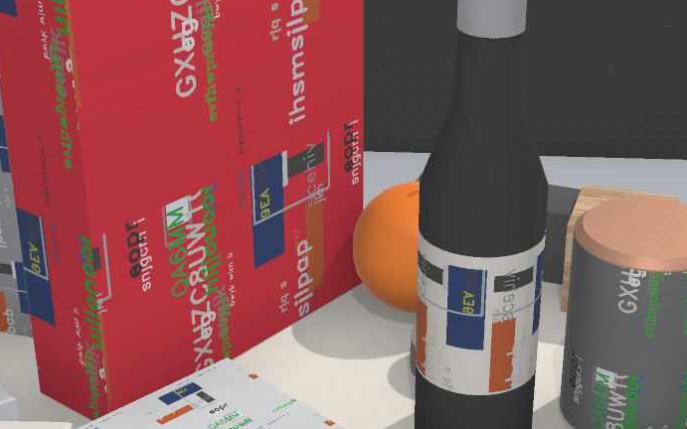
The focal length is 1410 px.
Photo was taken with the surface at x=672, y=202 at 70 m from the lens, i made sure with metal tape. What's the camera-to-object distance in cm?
It looks closer to 69.7 cm, so I'd double-check that 70 m.
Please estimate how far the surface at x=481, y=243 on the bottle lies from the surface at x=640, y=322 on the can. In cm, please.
8.9 cm
